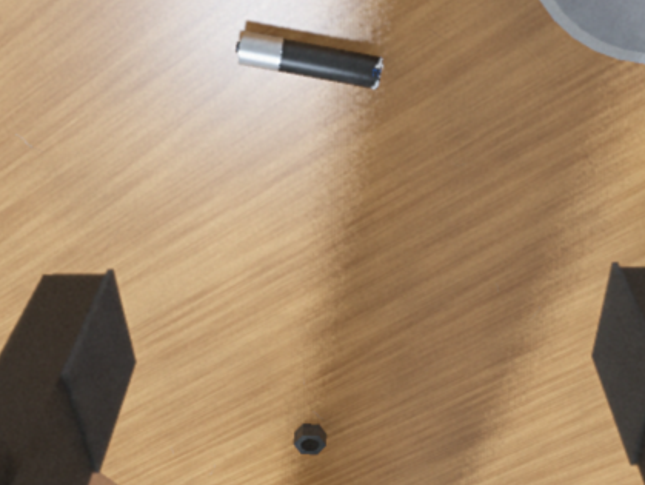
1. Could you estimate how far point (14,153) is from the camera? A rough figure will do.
about 26 centimetres
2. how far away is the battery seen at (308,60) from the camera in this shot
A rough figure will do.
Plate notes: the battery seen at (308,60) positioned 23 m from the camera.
Roughly 23 centimetres. The 23 m figure must have the wrong number or unit.
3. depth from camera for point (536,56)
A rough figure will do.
about 24 centimetres
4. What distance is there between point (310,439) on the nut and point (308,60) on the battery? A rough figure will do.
about 19 centimetres
